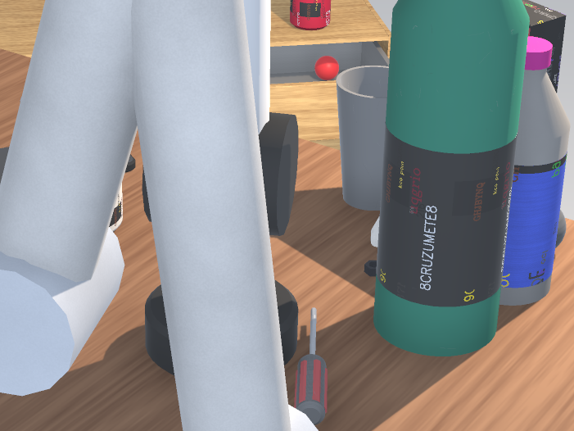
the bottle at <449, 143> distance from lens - 99.2 cm.
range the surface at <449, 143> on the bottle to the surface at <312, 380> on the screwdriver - 17.6 cm.
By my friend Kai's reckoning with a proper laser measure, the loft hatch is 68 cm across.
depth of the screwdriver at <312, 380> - 100.3 cm.
